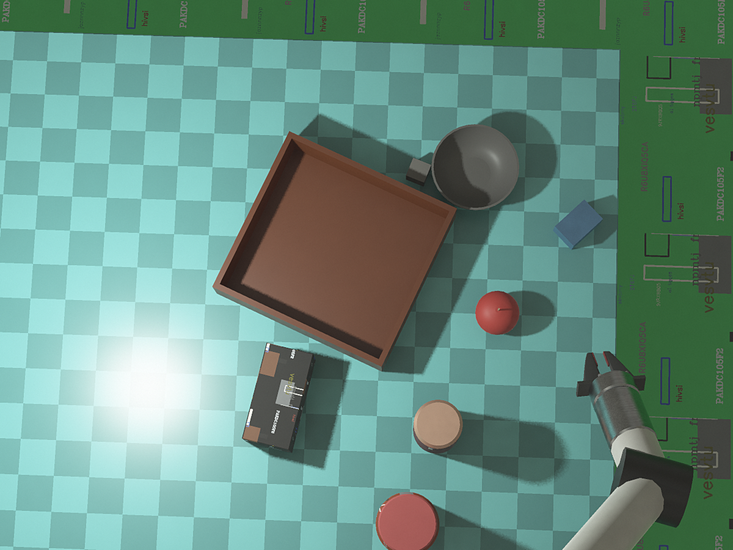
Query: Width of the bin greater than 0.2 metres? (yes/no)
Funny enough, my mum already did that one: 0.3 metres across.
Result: yes
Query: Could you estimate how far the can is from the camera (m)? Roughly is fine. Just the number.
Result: 2.6
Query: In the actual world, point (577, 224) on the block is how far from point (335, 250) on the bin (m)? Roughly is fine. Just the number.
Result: 0.4
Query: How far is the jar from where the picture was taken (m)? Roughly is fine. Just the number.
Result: 2.6
